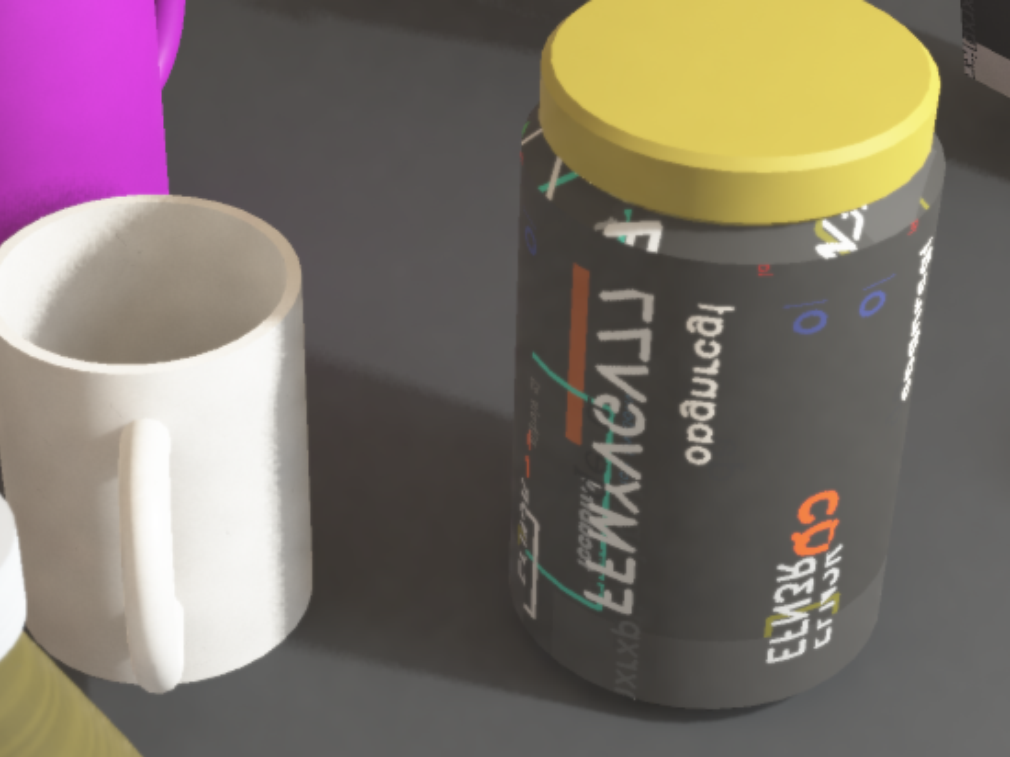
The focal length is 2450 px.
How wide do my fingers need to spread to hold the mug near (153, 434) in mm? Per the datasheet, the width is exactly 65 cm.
About 65 mm, going by the photo. Is 65 cm a typo?

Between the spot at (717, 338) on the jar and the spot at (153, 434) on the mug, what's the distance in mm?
114 mm

